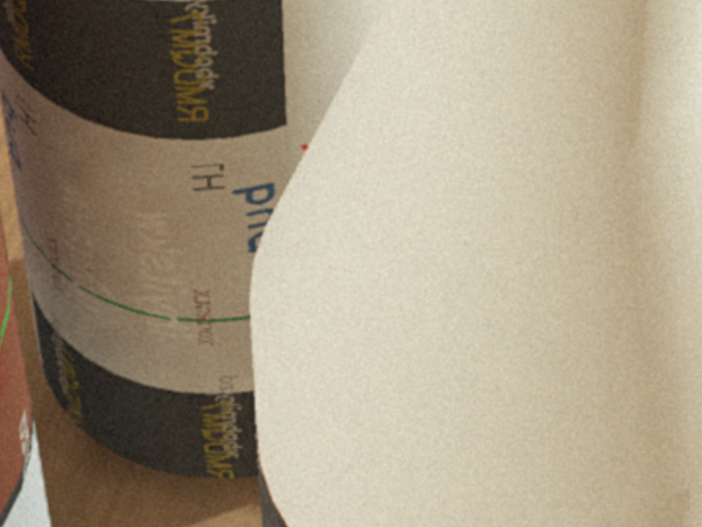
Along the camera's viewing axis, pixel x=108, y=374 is 0.432 meters out.
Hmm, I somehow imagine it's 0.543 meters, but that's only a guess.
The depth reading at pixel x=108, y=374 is 0.432 meters.
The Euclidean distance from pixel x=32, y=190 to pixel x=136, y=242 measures 0.02 meters.
